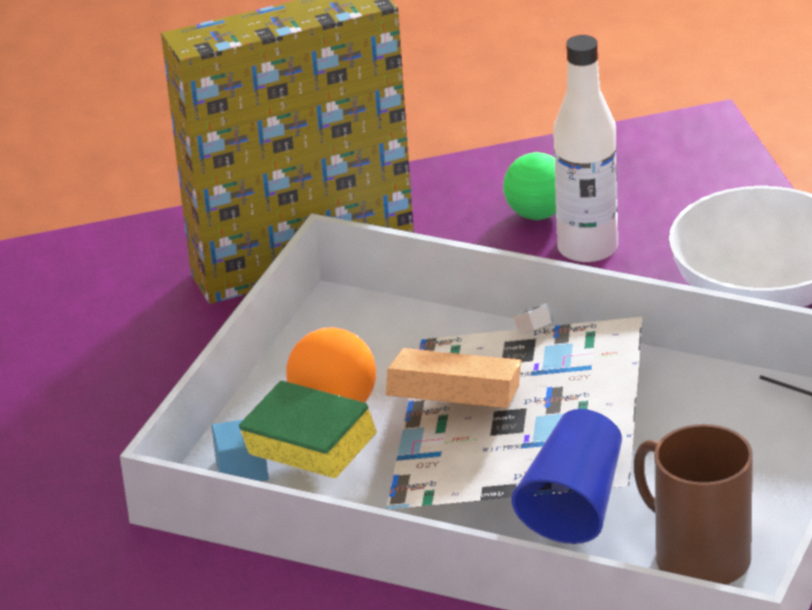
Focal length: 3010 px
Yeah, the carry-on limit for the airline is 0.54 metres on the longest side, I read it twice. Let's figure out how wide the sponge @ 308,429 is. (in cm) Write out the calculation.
Distance from the camera ≈ 263.8 cm
Opposite edges: (296, 467), (318, 390)
Size in pixels = √((318 − 296)² + (467 − 390)²) = 80 px
Actual size = distance from the camera × size in pixels / focal length = 263.8 × 80 / 3010 = 7.0 cm
